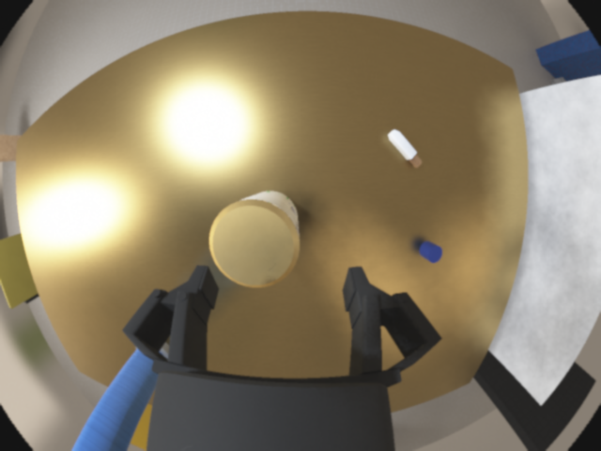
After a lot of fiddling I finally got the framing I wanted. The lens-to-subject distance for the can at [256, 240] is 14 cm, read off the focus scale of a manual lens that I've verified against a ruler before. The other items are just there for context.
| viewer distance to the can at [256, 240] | 14 cm |
